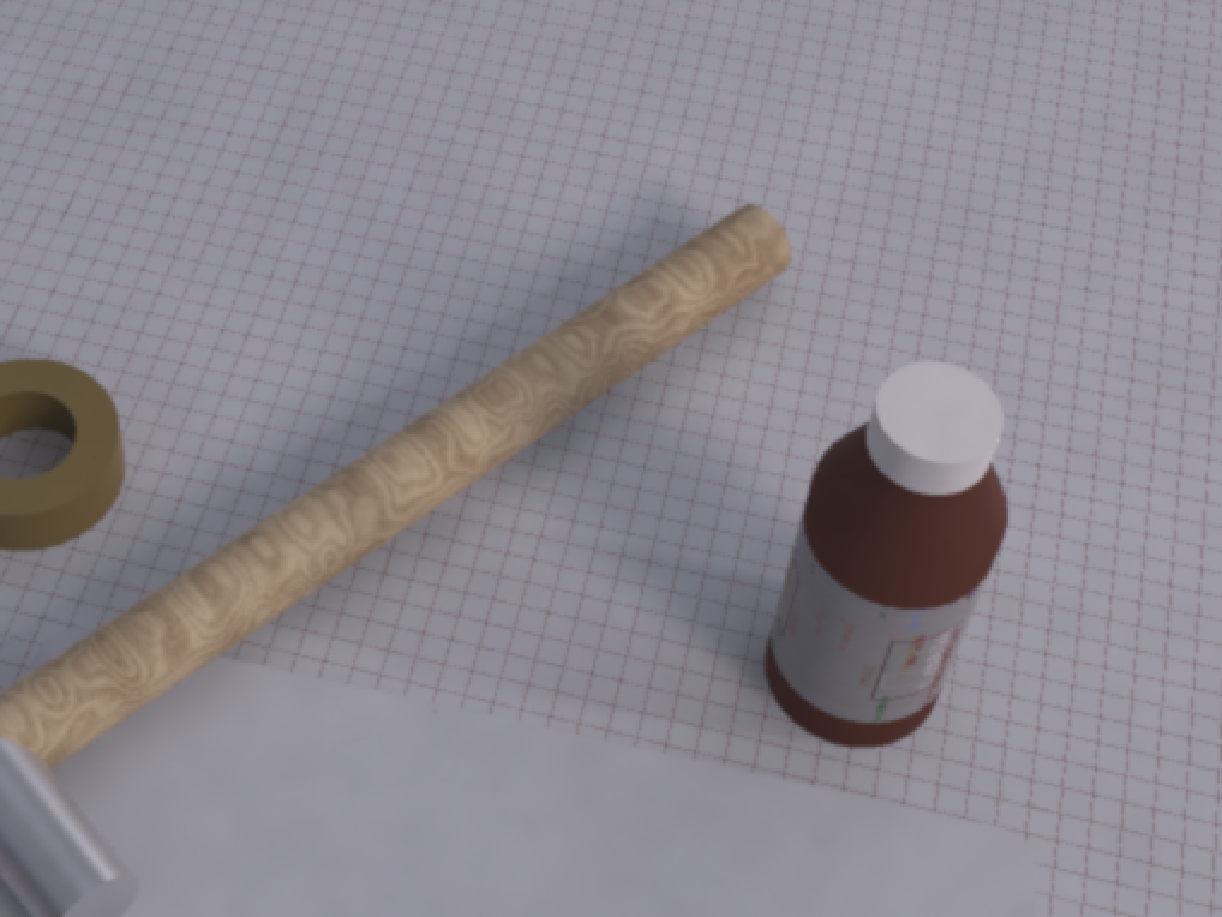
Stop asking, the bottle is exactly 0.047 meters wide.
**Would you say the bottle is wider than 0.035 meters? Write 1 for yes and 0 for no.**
1

